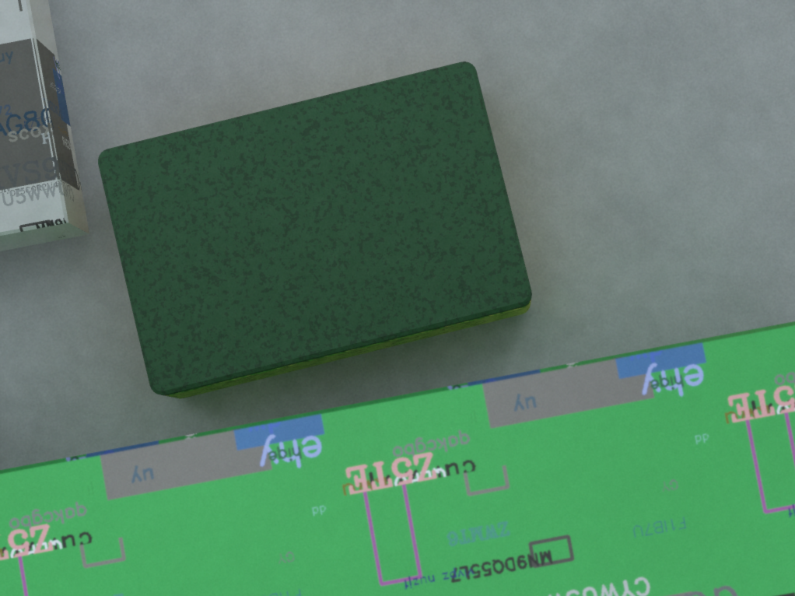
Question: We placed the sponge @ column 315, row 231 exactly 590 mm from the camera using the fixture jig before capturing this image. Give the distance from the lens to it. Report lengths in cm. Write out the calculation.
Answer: Depth = 59.0 cm (your figure)
So the depth is 59.0 cm.
